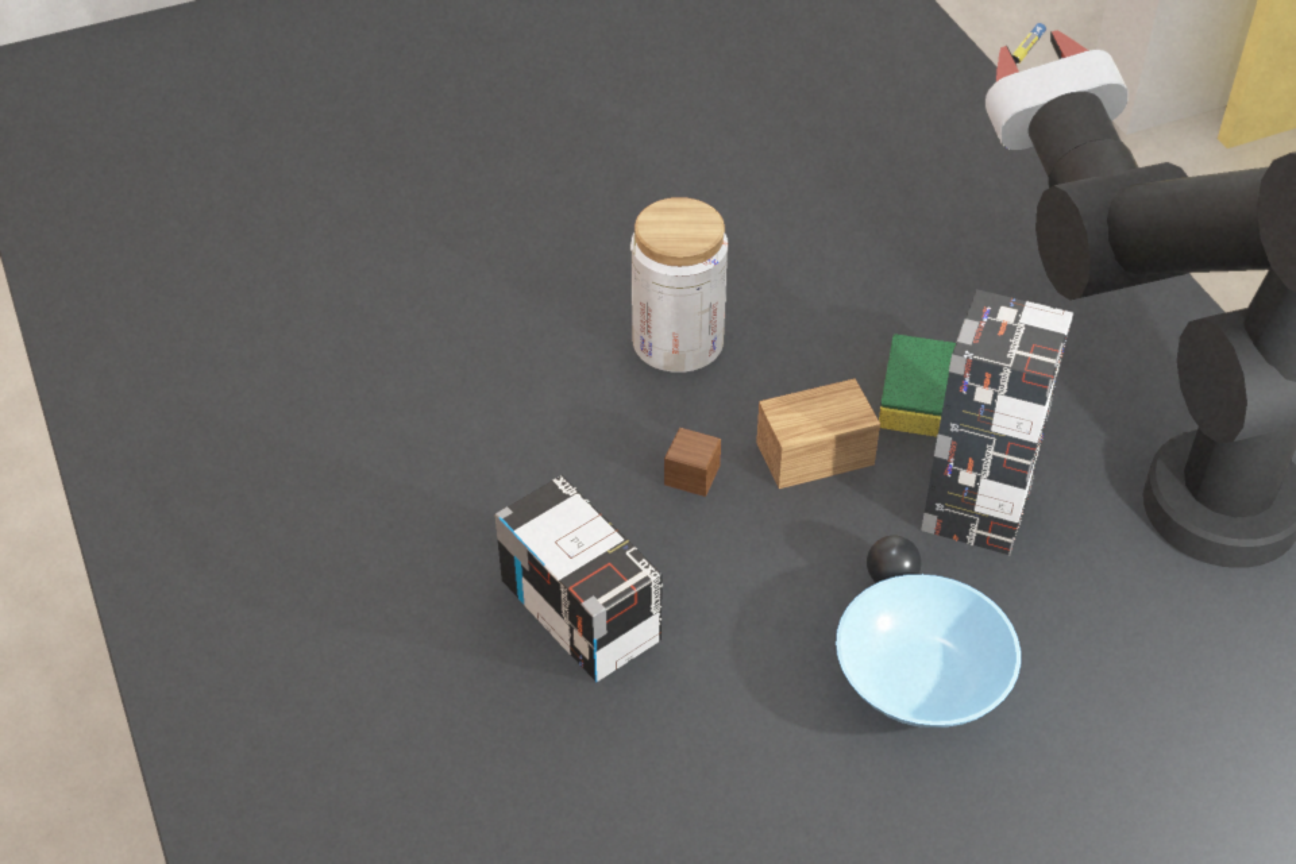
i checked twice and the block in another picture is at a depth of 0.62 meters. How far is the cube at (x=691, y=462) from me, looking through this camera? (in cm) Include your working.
Physical size ≈ 4.3 cm
Endpoints: (667, 454), (717, 469)
Size in pixels = √((717 - 667)² + (469 - 454)²) = 52 px
Focal length ≈ 1790 px
Distance from the camera = focal length × physical size / size in pixels = 1790 × 4.3 / 52 = 148.0 cm
